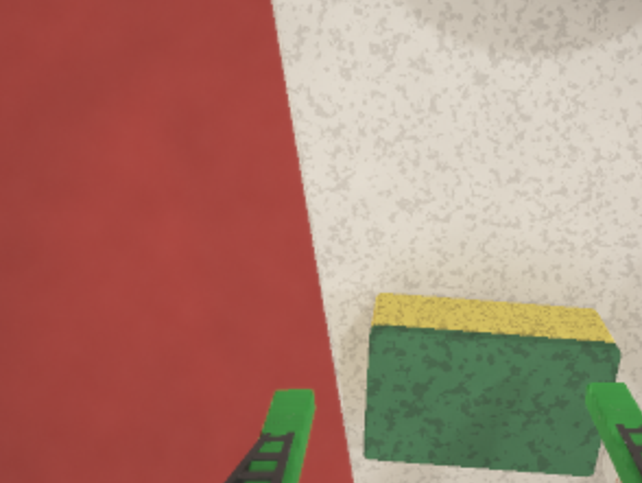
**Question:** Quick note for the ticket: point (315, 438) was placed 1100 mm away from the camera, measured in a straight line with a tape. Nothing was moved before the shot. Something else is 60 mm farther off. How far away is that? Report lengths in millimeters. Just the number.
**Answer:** 1160

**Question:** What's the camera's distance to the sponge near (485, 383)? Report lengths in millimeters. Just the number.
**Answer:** 183

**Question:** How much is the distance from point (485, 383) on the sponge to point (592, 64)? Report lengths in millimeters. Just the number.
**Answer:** 115

